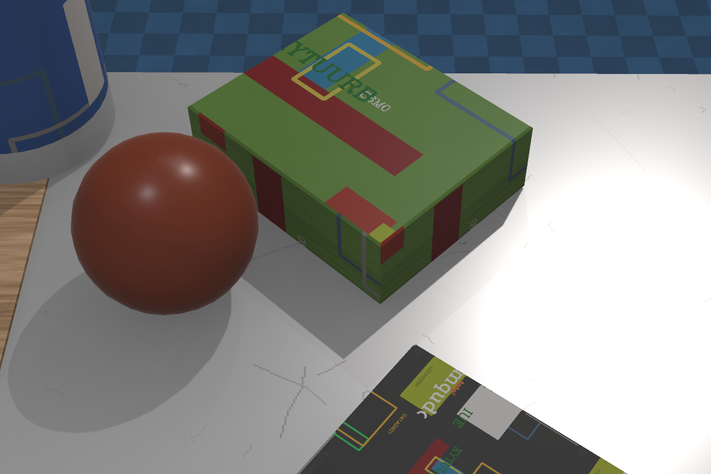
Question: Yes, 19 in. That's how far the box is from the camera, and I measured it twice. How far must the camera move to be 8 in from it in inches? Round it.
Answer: 11 in

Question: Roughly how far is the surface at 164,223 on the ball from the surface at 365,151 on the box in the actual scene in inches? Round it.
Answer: around 4 in

